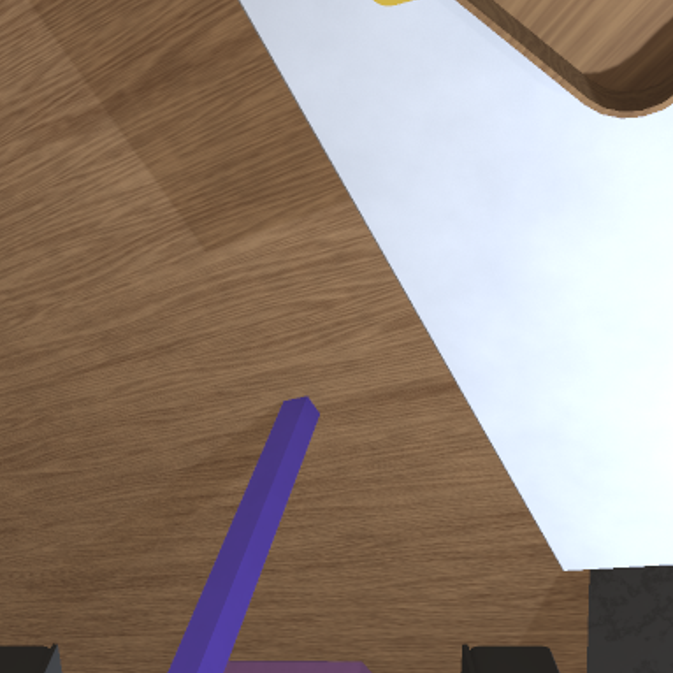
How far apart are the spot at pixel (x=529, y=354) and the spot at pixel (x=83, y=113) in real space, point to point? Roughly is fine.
A straight line from the spot at pixel (x=529, y=354) to the spot at pixel (x=83, y=113) would be 130 centimetres long.
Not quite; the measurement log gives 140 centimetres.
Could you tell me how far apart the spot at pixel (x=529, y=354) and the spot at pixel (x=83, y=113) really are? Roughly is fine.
A string stretched from the spot at pixel (x=529, y=354) to the spot at pixel (x=83, y=113) would measure 140 centimetres.
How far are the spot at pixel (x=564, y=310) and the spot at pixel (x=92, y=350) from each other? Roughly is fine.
A straight line from the spot at pixel (x=564, y=310) to the spot at pixel (x=92, y=350) would be 187 centimetres long.
